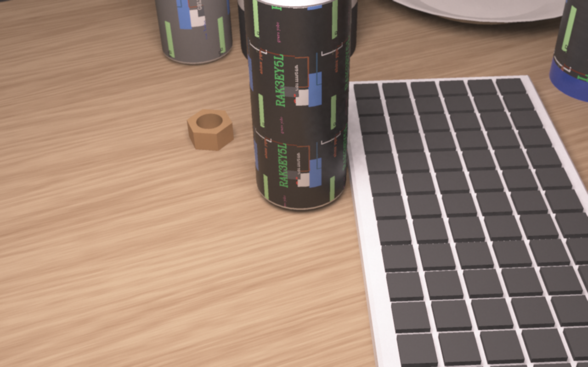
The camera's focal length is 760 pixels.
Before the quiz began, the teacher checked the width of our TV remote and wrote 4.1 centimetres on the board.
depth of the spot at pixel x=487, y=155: 44 centimetres.
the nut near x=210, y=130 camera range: 47.1 centimetres.
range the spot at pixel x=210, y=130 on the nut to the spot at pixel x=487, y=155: 16.8 centimetres.
